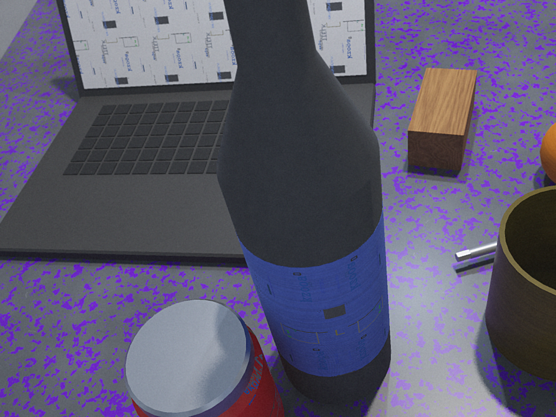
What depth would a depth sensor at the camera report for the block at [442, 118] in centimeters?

Estimated at 48.1 centimeters.

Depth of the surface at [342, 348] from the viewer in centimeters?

Roughly 31.7 centimeters from the viewpoint.

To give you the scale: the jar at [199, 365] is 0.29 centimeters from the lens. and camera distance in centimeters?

That 0.29 centimeters doesn't fit this picture. I'd estimate 29.4 centimeters.

